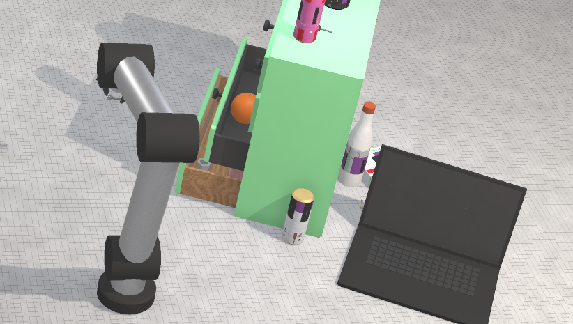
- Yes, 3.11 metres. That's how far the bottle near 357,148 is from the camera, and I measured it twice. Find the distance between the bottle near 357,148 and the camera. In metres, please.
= 3.11
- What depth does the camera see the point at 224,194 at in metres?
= 3
